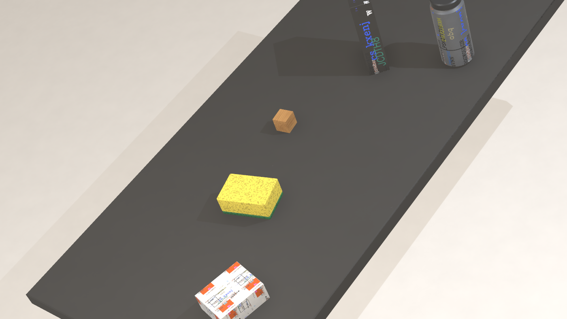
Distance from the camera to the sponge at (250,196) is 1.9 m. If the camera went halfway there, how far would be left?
0.95 m

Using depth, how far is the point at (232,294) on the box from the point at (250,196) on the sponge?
0.21 m

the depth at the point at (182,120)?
3.14 m

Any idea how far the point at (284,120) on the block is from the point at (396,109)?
0.21 m

